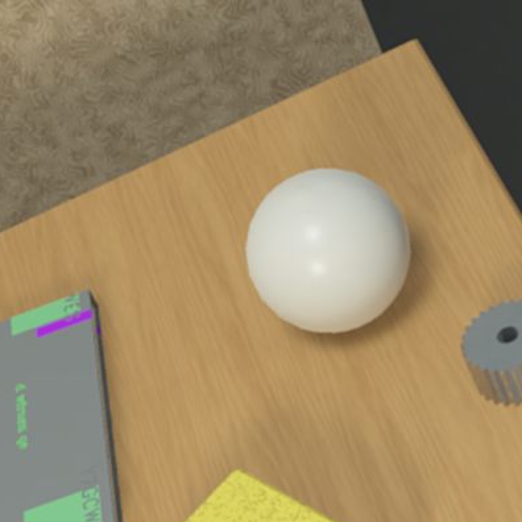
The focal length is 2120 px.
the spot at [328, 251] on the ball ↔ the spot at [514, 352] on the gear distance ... 84 millimeters
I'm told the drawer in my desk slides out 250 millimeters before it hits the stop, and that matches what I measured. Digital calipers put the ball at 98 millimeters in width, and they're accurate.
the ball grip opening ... 98 millimeters
